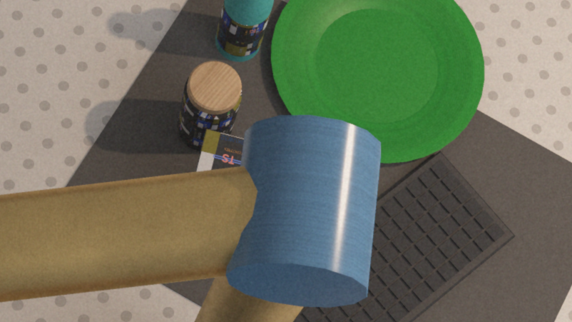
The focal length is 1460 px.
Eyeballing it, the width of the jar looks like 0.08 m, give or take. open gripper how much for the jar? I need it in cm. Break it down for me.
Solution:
Depth ≈ 155.4 cm
Opposite edges: (182, 99), (237, 113)
Size in pixels = √((237 - 182)² + (113 - 99)²) = 57 px
True size = depth × size in pixels / focal length = 155.4 × 57 / 1460 = 6.1 cm
